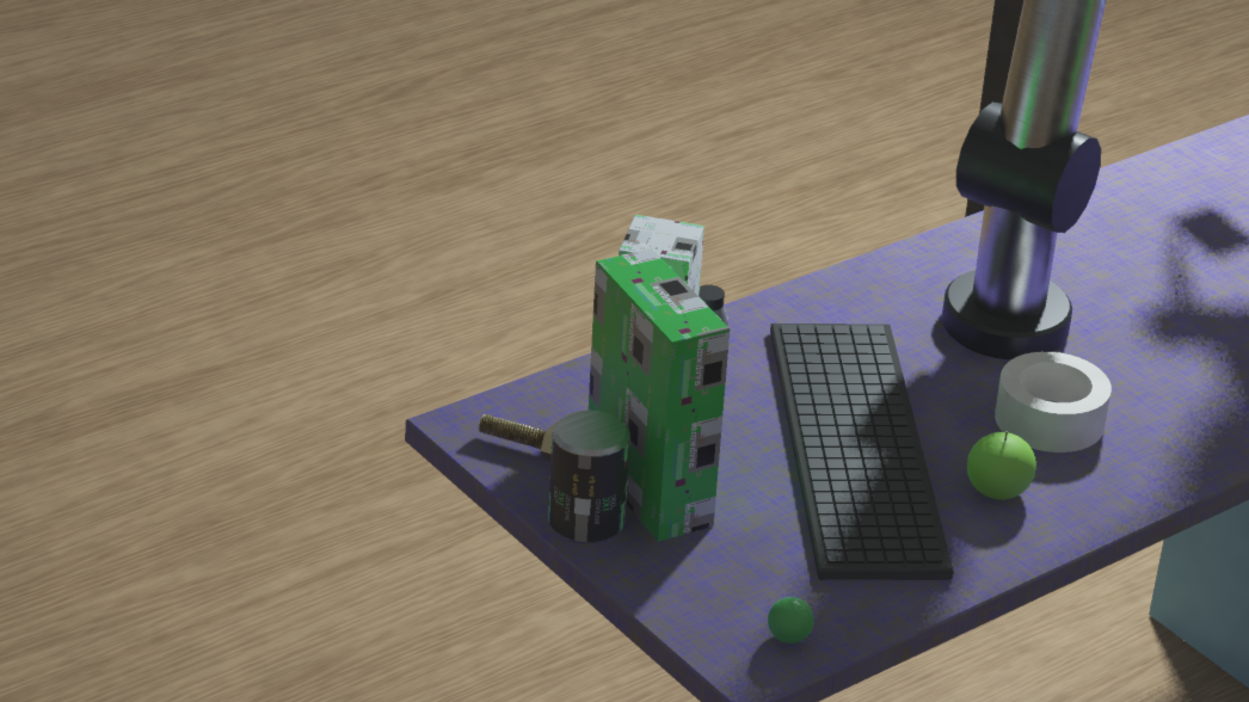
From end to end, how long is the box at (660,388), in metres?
Estimated 0.26 m.
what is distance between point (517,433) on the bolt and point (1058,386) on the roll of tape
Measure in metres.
About 0.58 m, straight-line.
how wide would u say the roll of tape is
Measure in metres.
The roll of tape: about 0.11 m.
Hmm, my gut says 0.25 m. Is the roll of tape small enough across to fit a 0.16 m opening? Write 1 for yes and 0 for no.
1
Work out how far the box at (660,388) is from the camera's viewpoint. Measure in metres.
I'd estimate 2.67 m.
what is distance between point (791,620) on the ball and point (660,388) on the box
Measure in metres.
roughly 0.25 m
